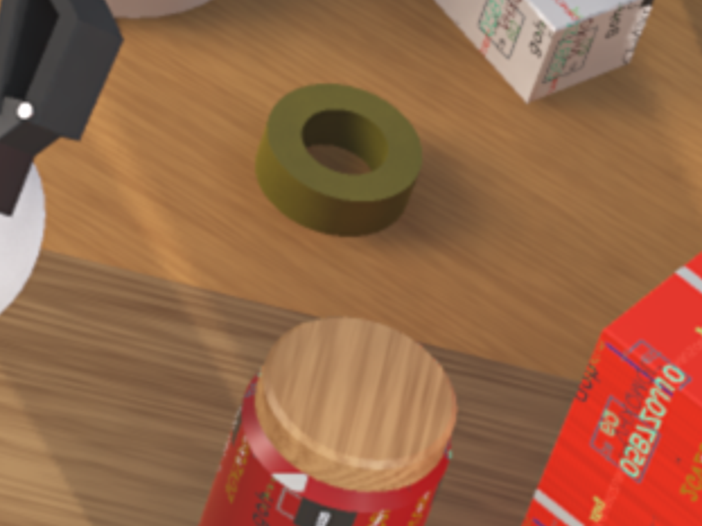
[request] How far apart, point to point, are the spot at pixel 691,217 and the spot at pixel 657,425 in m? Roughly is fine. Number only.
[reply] 0.3
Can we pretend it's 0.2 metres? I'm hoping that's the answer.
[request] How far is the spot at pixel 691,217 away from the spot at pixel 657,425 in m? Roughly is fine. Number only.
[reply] 0.3
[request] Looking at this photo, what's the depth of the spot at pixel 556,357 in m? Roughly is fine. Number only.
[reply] 2.1
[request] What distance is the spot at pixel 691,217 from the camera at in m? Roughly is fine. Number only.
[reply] 2.1
